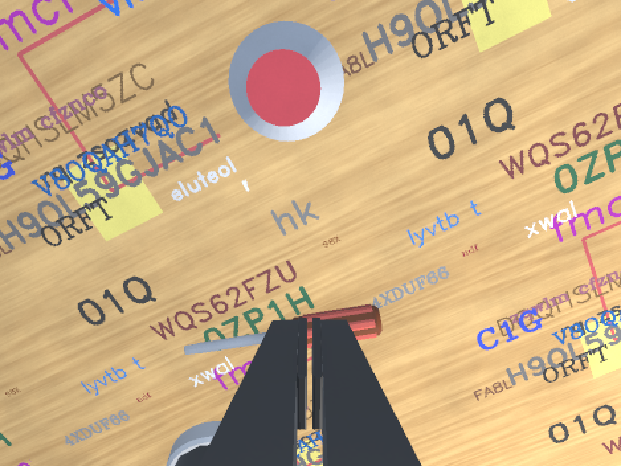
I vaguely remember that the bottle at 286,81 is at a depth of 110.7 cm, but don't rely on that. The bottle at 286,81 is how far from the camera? 18.4 cm
